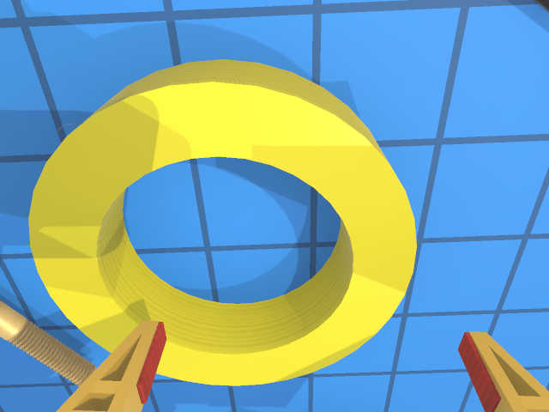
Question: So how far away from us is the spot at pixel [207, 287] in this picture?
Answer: 15.4 centimeters

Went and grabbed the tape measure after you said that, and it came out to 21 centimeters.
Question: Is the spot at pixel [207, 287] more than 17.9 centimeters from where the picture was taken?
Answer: yes

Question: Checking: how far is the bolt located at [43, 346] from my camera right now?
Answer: 20.9 centimeters

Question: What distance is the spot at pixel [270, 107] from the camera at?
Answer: 12.5 centimeters

